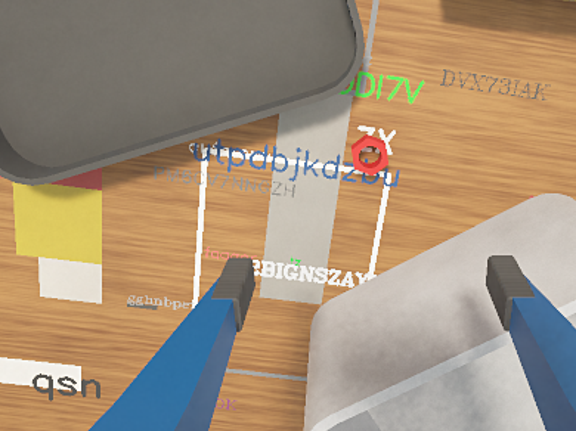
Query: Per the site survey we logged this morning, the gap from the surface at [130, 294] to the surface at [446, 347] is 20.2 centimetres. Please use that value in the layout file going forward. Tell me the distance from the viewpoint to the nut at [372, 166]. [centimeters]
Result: about 30.4 centimetres
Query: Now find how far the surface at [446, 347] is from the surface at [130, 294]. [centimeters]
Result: 20.2 centimetres
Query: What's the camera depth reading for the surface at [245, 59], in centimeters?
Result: about 29.1 centimetres
